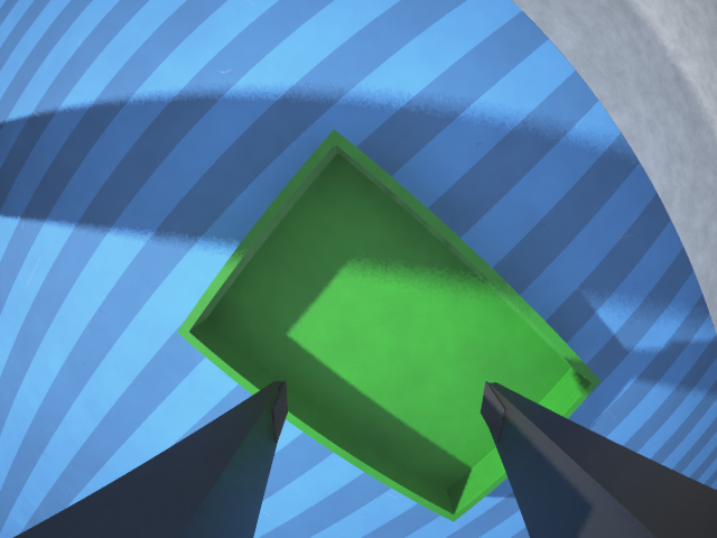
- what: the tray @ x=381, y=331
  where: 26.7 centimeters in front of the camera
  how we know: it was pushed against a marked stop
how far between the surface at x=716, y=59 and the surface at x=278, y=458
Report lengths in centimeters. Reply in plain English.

I get 248.7 centimeters.

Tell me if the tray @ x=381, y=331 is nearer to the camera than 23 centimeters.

no

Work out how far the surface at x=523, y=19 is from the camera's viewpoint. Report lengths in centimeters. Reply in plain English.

23.4 centimeters.

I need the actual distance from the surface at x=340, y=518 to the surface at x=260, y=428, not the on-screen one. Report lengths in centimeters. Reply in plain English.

26 centimeters

